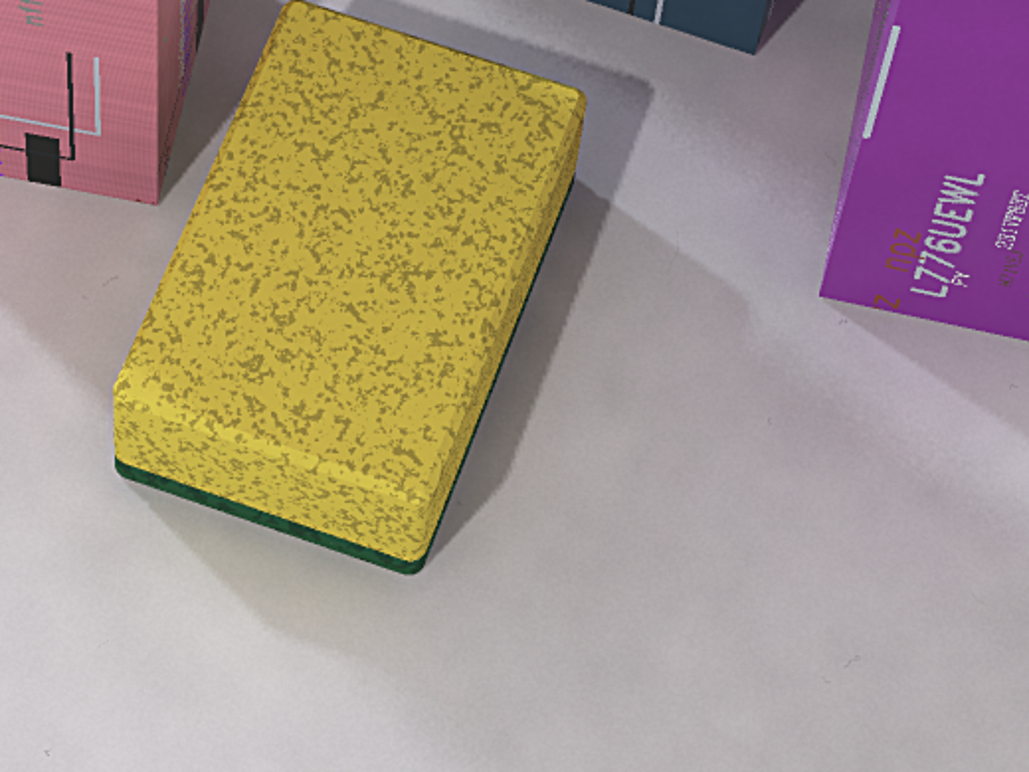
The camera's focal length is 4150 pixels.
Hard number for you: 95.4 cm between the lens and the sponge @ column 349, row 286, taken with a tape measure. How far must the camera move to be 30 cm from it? 65.4 cm
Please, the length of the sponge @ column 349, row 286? about 12.3 cm
